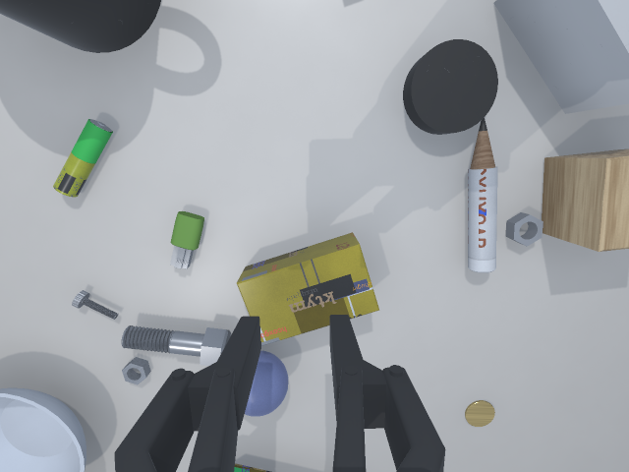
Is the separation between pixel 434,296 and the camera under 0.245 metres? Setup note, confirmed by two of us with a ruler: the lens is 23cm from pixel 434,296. Yes.
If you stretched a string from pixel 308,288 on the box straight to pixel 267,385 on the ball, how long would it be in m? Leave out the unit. 0.065
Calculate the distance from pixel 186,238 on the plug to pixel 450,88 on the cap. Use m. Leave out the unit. 0.172
